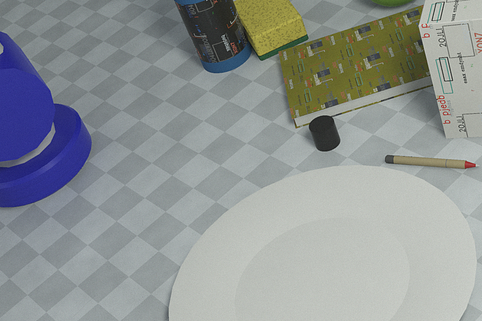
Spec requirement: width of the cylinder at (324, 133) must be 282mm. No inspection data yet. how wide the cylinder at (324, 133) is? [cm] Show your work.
Depth ≈ 90.6 cm
Endpoints: (312, 137), (336, 129)
Apparent size = √((336 - 312)² + (137 - 129)²) = 25 px
Focal length ≈ 960 px
Physical size = depth · apparent size / focal length = 90.6 · 25 / 960 = 2.4 cm
